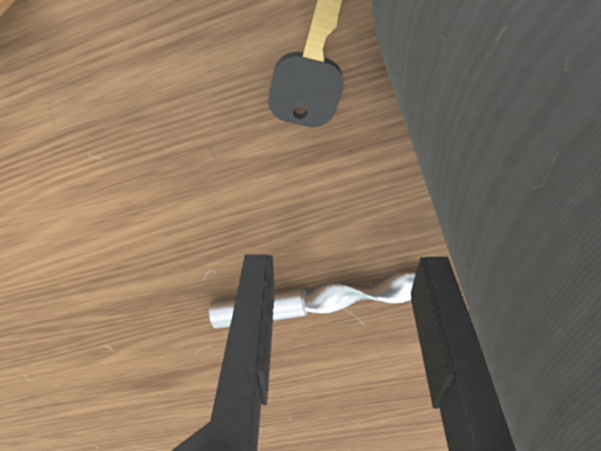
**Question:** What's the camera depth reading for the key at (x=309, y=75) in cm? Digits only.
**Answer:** 11.2

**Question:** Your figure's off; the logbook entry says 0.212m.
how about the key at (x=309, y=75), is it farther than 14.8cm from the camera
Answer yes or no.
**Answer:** Yes

